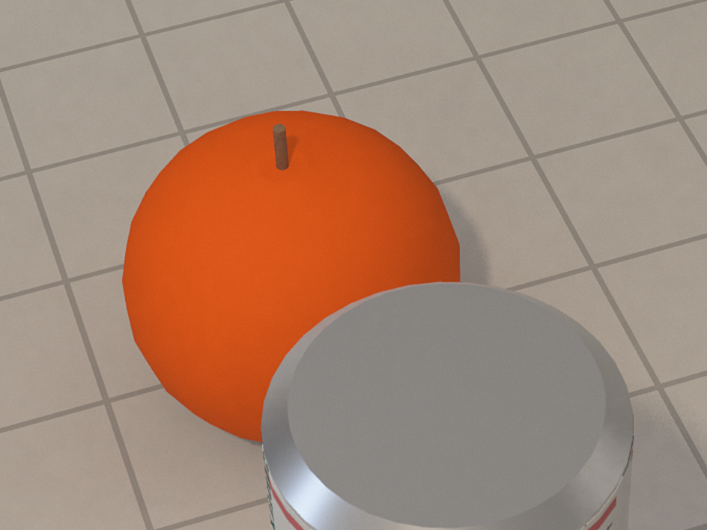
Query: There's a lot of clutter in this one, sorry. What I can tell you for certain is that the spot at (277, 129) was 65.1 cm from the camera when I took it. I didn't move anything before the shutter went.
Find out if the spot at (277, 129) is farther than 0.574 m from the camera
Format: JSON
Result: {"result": true}
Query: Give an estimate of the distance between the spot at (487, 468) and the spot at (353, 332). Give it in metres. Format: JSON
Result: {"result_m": 0.044}
